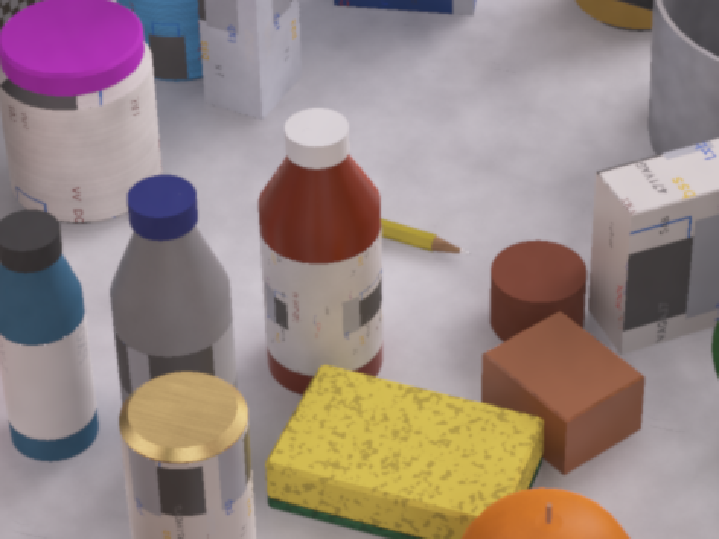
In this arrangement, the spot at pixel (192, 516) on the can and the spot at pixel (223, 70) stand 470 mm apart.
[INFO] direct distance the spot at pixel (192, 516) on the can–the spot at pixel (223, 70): 470 mm
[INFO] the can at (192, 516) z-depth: 1042 mm
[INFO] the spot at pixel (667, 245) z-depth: 1240 mm
